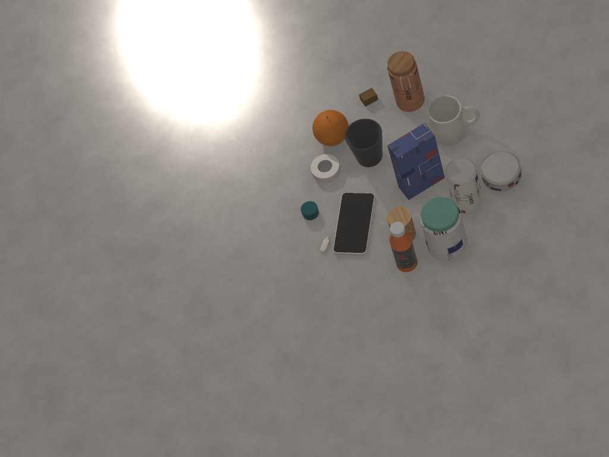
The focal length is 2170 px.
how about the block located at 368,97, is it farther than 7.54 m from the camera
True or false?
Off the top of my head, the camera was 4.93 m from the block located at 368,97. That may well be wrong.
False.

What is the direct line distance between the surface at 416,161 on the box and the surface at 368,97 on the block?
0.29 m.

